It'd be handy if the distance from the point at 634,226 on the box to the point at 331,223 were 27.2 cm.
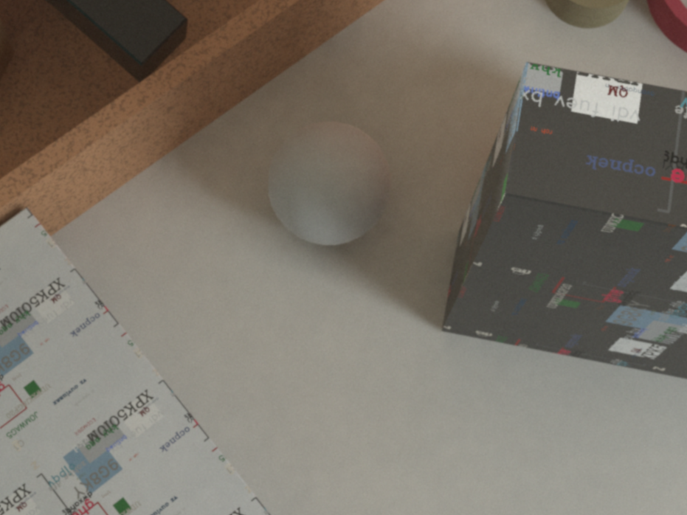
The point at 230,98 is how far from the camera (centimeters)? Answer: 75.9 centimeters
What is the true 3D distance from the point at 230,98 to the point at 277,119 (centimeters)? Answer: 3.1 centimeters
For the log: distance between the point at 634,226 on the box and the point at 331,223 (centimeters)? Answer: 20.4 centimeters
